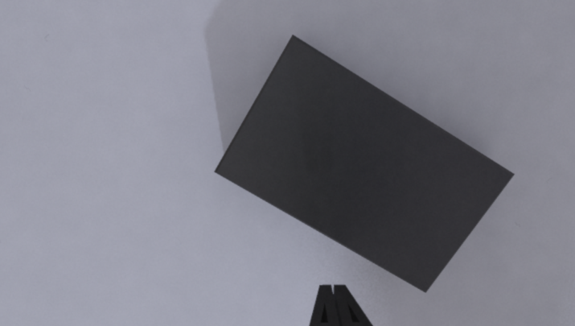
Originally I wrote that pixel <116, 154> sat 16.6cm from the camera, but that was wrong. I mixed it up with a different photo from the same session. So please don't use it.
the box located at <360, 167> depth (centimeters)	13.4
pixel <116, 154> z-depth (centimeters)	15.6
